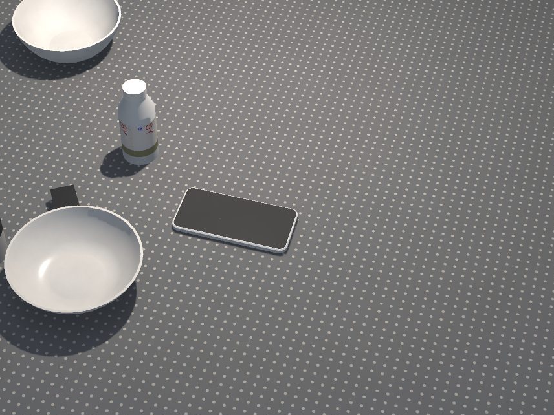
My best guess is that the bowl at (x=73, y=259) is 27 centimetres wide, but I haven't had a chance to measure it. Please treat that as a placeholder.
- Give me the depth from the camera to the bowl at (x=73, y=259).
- Roughly 129 centimetres.
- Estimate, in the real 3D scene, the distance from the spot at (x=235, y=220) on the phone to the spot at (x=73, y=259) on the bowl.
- Estimated: 21 centimetres.
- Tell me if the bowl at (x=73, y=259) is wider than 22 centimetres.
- No
